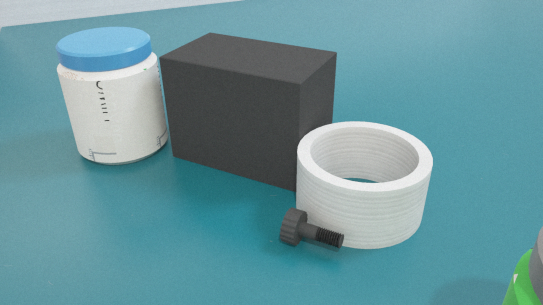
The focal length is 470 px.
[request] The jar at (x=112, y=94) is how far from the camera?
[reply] The camera is 367 mm from the jar at (x=112, y=94).
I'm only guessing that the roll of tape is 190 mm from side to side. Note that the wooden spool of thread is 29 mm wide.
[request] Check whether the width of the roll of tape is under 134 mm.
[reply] yes
